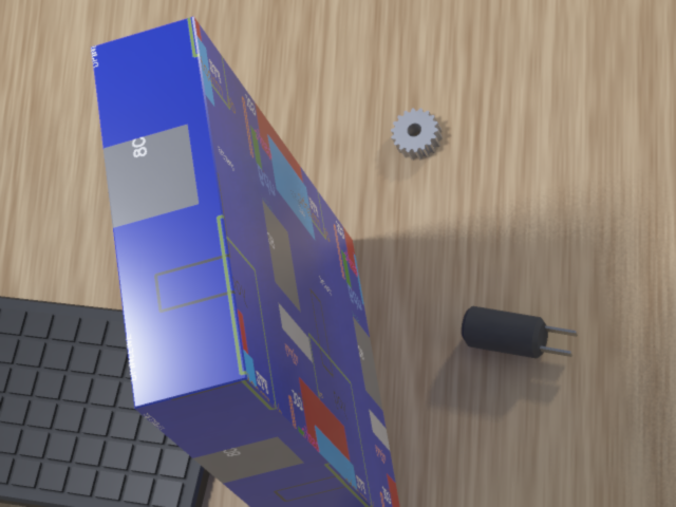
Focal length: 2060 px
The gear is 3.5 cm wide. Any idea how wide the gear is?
3.5 cm wide.
